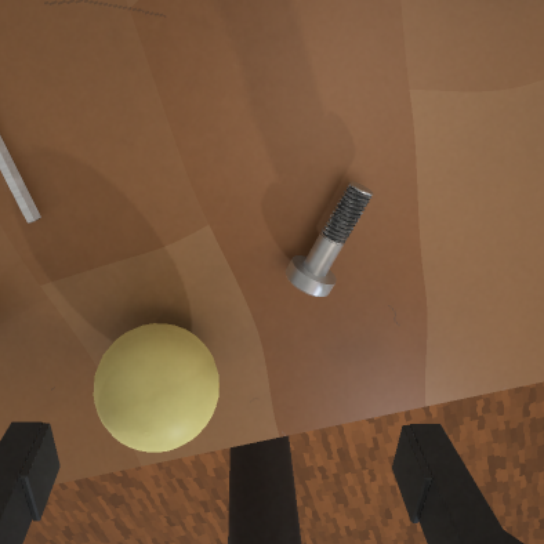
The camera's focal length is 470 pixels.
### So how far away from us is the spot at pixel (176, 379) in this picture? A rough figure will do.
13 centimeters

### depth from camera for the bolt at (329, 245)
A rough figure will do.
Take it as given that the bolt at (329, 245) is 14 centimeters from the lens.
14 centimeters

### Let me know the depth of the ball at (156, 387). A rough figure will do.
13 centimeters

